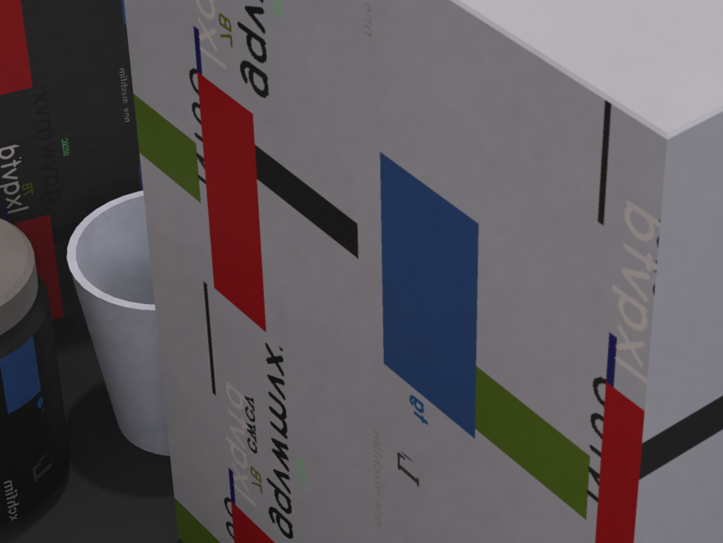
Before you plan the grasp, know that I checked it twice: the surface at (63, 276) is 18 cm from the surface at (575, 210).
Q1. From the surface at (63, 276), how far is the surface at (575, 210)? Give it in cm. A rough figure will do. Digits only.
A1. 18

